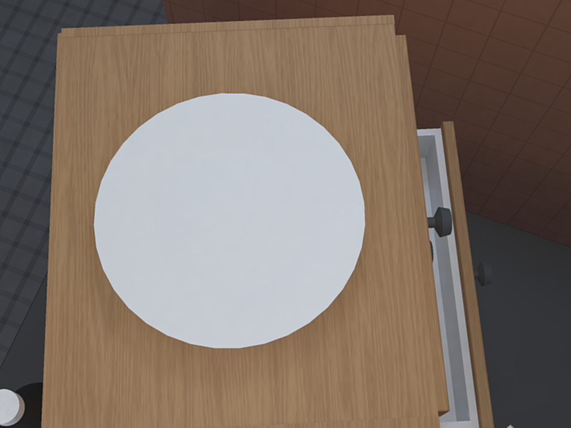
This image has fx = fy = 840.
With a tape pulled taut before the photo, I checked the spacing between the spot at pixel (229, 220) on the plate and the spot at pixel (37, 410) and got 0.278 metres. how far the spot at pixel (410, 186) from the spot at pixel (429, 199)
I get 0.307 metres.
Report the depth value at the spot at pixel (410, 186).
Depth: 0.722 metres.
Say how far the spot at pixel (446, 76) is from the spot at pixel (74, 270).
I get 0.608 metres.
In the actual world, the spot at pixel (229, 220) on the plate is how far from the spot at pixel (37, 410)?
That's given as 0.278 metres.
